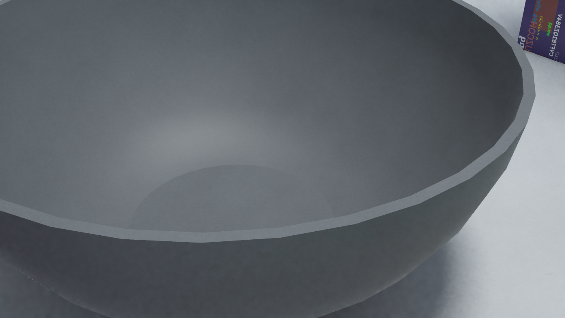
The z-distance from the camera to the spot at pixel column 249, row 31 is 11.1 in.
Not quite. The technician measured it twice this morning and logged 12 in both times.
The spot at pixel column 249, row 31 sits 12 in from the camera.
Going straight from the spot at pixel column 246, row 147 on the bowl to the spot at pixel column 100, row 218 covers 2.7 in.
